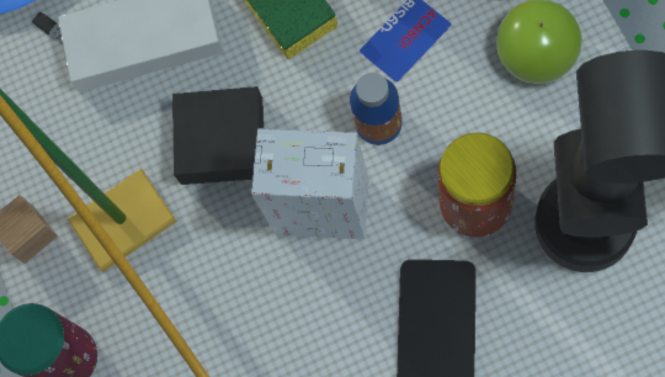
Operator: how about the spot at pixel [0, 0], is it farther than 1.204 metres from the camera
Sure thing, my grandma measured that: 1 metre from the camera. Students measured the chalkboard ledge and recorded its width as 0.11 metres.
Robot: Nope.
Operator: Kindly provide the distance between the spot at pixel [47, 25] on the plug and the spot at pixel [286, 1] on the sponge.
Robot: About 0.192 metres.
